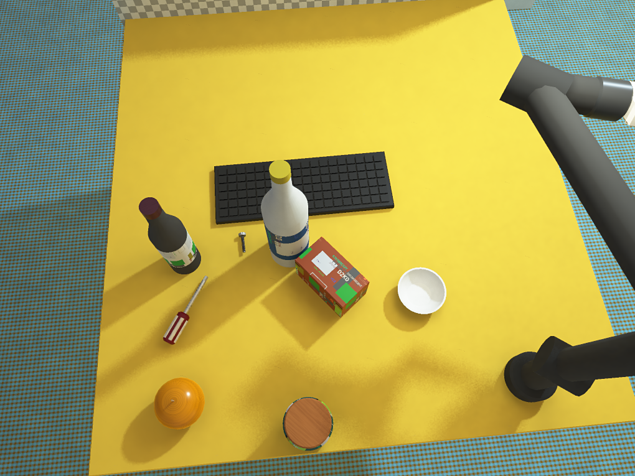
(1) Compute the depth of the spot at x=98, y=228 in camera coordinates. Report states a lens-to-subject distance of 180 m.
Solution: It looks closer to 177.7 cm, so I'd double-check that 180 m.
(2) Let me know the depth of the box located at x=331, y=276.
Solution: Looks like 86.8 cm.
